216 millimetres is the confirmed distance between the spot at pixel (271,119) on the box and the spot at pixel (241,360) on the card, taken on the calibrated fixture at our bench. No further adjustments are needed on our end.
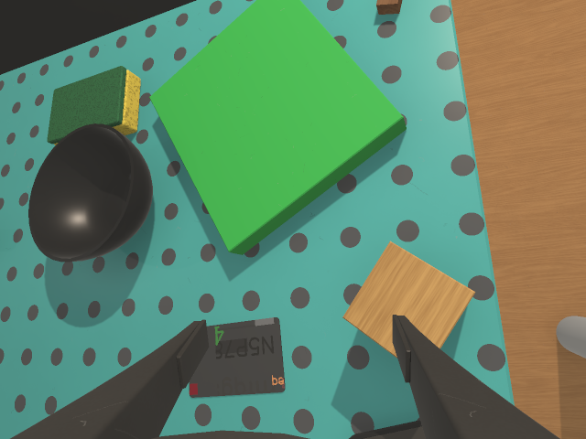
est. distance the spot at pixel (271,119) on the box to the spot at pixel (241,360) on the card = 216 millimetres
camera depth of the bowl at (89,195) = 420 millimetres
